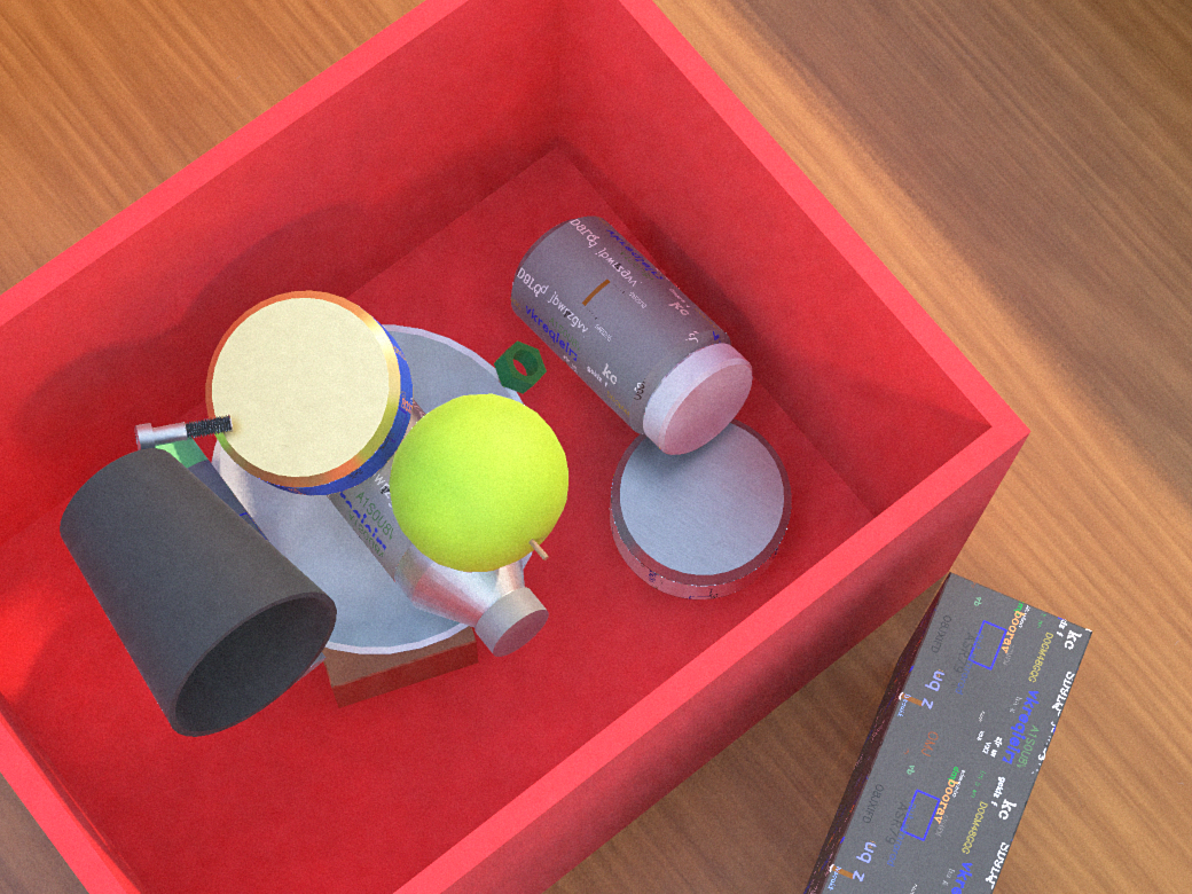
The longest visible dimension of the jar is 0.123 metres.
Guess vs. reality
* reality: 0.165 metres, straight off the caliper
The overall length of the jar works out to 0.165 metres.
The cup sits 1.357 metres from the camera.
